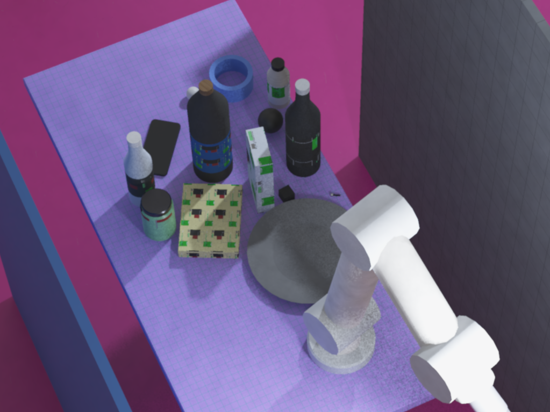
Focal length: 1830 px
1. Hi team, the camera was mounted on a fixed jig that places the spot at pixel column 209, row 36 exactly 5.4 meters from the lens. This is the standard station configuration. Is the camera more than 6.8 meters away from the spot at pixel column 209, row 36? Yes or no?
No.
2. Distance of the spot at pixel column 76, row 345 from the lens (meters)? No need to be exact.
The depth is 4.5 meters.
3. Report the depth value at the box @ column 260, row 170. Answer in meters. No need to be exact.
Depth: 4.9 meters.
